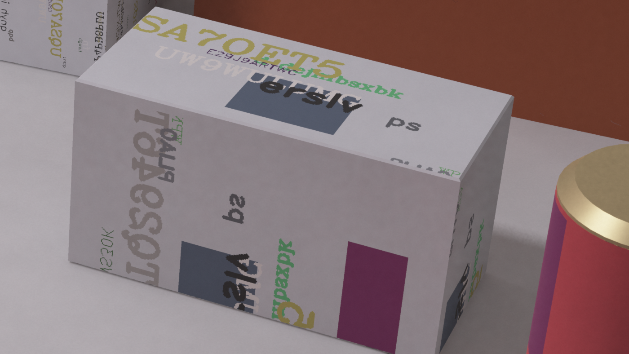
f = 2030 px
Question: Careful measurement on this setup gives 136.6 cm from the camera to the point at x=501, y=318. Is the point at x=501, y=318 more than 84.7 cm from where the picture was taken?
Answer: yes

